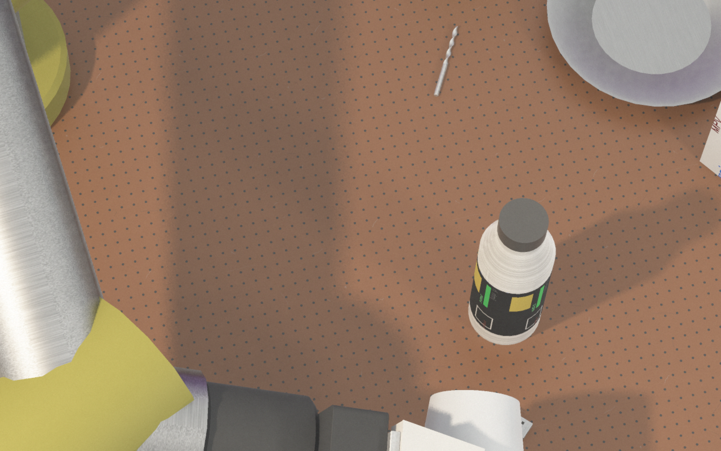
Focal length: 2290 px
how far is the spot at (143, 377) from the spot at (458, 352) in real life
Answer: about 0.29m
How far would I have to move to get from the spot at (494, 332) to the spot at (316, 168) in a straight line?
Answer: about 0.17m
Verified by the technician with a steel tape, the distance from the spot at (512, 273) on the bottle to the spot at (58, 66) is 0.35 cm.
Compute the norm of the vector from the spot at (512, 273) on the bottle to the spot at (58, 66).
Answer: Roughly 0.35m. The 0.35 cm figure must have the wrong number or unit.
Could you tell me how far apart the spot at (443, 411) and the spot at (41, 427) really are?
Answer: about 0.25m
